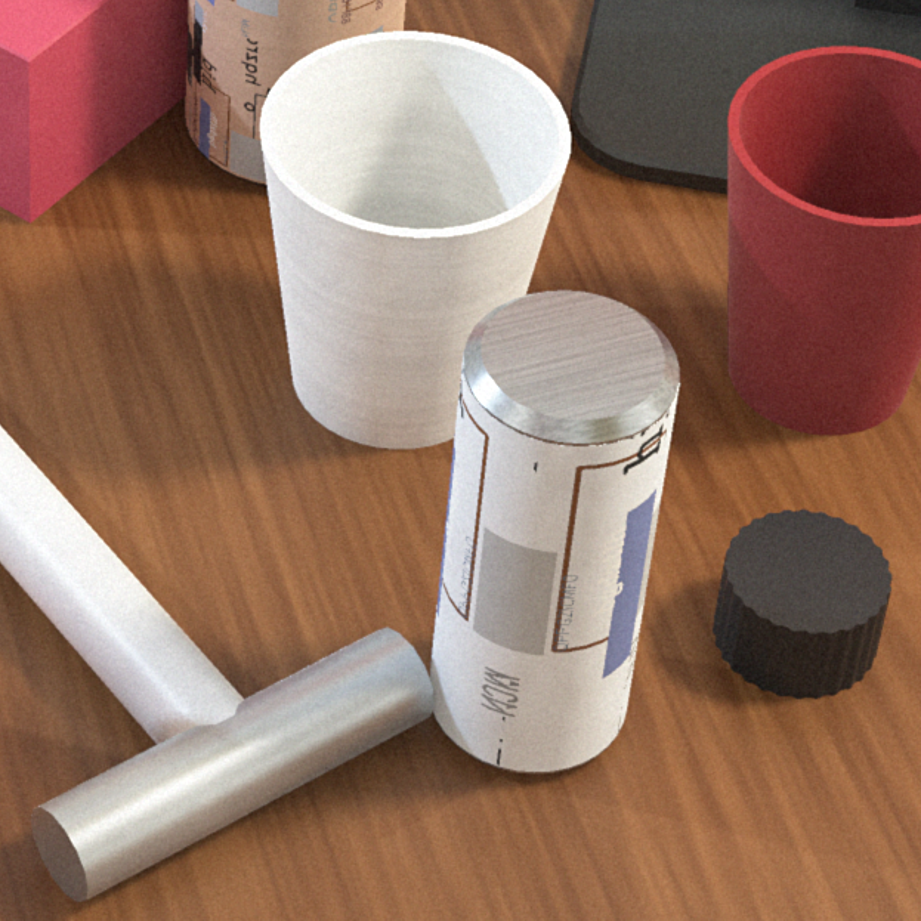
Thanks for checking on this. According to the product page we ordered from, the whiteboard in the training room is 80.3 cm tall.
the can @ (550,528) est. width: 5.1 cm
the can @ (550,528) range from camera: 91.5 cm
